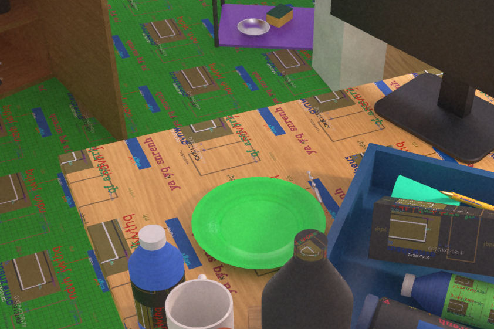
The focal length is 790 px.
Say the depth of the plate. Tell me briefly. It's about 115.1 cm away.
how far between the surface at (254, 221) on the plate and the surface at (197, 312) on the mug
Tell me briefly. About 22.7 cm.
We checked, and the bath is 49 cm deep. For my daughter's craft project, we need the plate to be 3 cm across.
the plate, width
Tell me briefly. 19.1 cm or so.
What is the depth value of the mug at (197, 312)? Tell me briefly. 96.1 cm from the camera.
